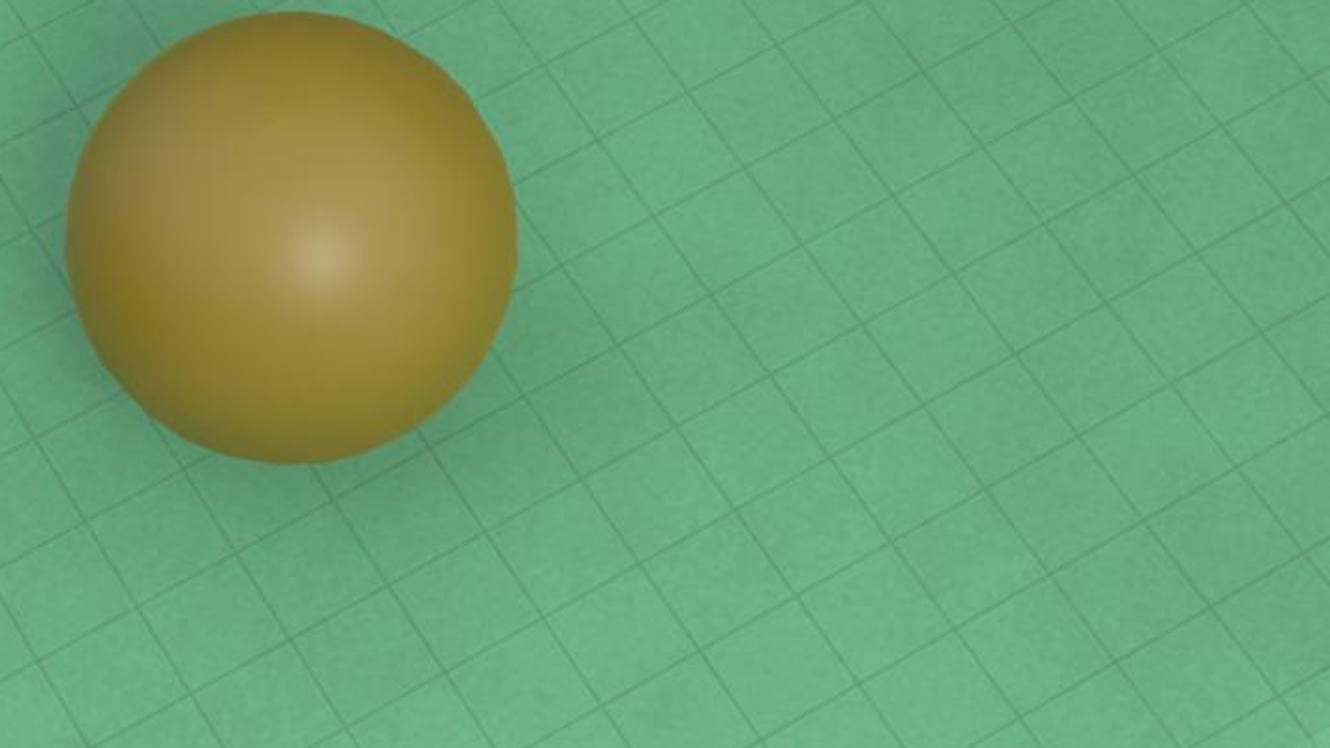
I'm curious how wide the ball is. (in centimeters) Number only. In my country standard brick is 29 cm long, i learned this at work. 3.9
